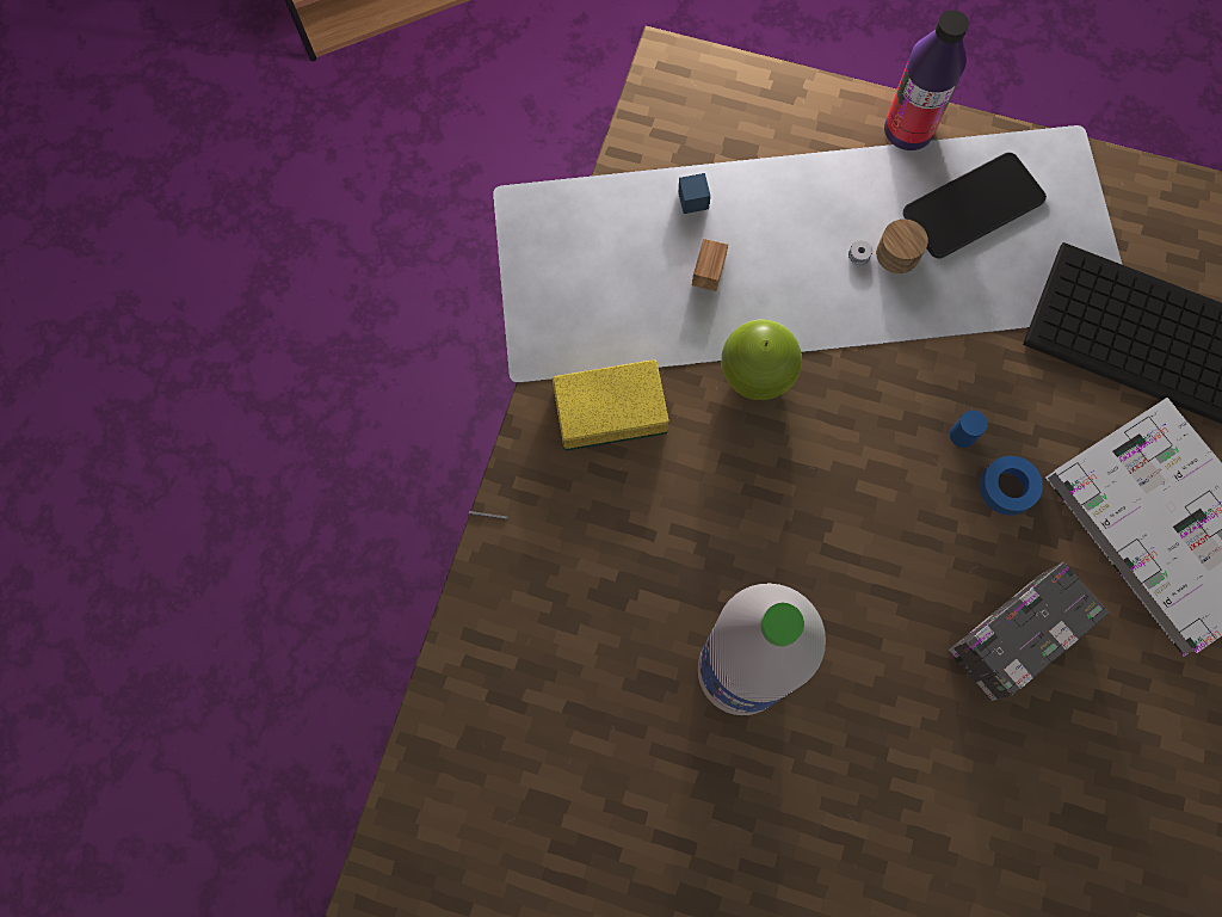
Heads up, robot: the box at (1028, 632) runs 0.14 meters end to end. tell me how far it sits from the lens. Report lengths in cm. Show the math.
Actual size ~ 14.0 cm (as stated)
Edges: (973, 678), (1084, 584)
Apparent size = sqrt((1084 - 973)**2 + (678 - 584)**2) = 145 px
Focal length ~ 1110 px
Distance from the camera = focal length * actual size / apparent size = 1110 * 14.0 / 145 = 107.2 cm
